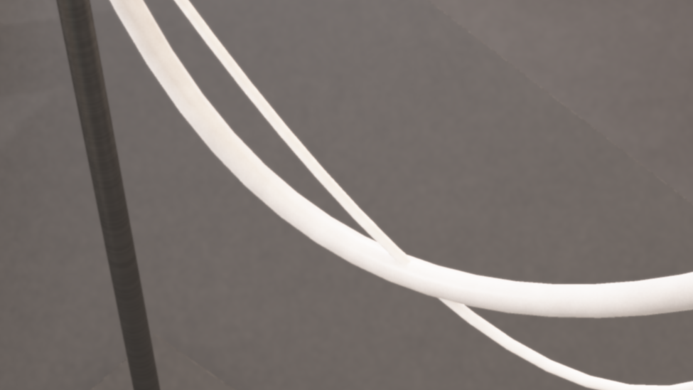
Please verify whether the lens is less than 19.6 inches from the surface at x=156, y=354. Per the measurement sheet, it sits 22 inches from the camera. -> no
